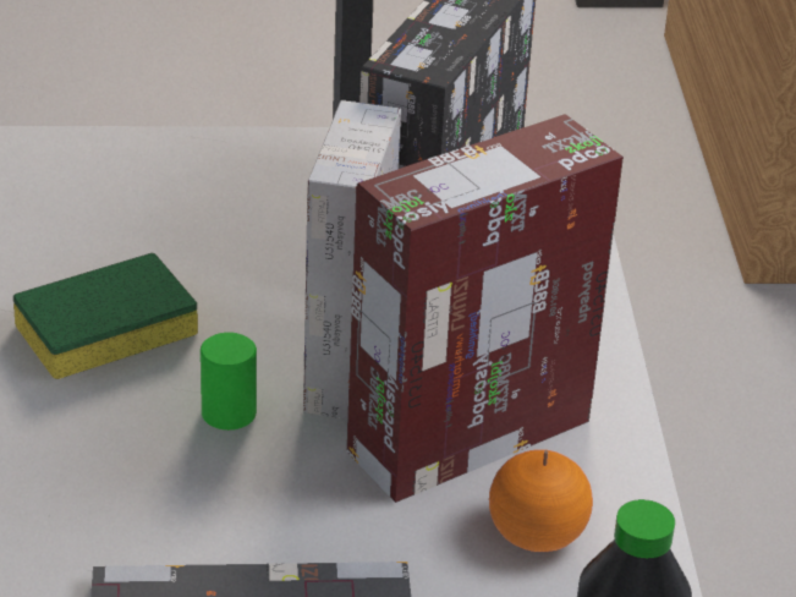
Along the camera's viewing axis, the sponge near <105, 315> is 1.4 meters out.
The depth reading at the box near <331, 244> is 1.28 meters.
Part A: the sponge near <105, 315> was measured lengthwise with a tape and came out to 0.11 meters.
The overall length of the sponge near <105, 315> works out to 0.11 meters.
